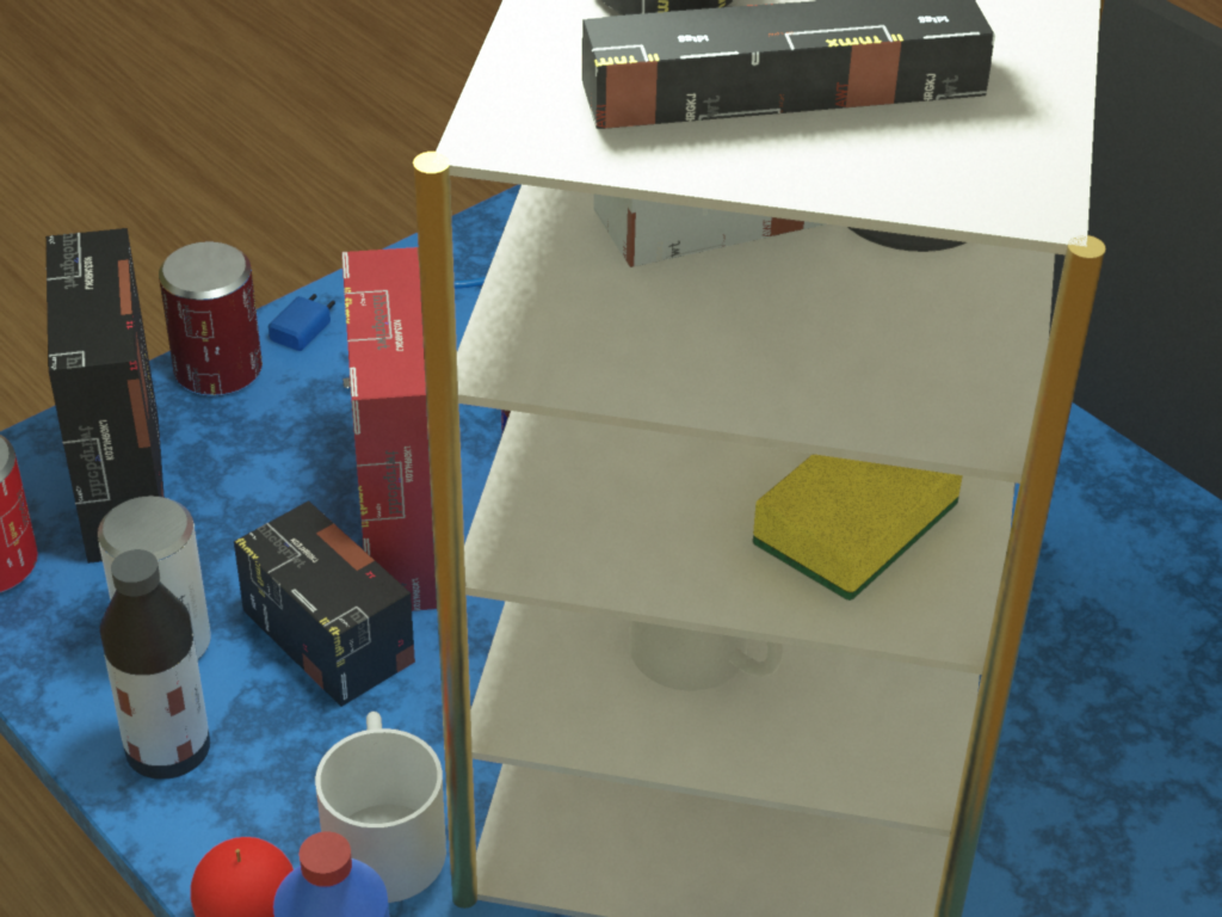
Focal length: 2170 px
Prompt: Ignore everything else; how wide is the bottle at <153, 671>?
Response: around 6 centimeters

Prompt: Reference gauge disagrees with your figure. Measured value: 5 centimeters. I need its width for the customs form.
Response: 5 centimeters

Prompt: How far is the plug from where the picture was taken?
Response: around 159 centimeters

